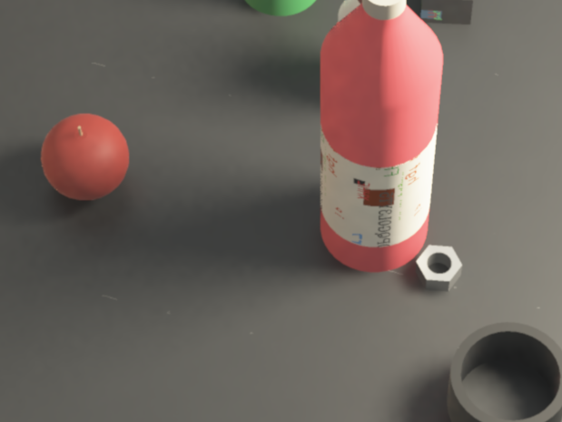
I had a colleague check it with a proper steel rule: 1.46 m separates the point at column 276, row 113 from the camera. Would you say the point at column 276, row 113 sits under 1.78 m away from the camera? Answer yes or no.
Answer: Yes
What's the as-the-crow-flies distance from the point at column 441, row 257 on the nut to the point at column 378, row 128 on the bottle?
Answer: It comes to 0.19 m.
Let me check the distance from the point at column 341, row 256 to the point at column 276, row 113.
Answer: Straight line: 0.14 m.
